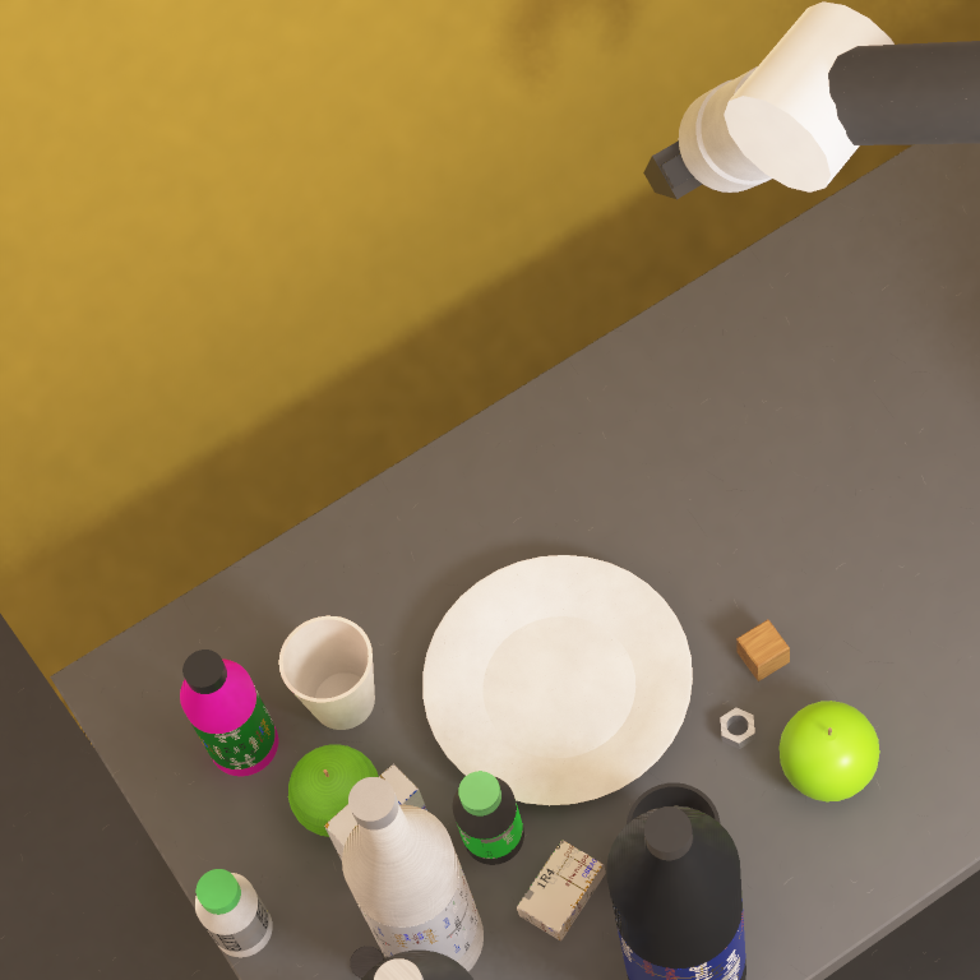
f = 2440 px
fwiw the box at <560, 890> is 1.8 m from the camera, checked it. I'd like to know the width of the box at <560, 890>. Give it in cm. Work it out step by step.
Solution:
Distance from the camera ≈ 180.0 cm (from the question)
Edge pixels: (539, 875), (583, 904)
Size in the image = sqrt((583 - 539)^2 + (904 - 875)^2) = 53 px
Actual size = distance from the camera * size in the image / focal length = 180.0 * 53 / 2440 = 3.9 cm
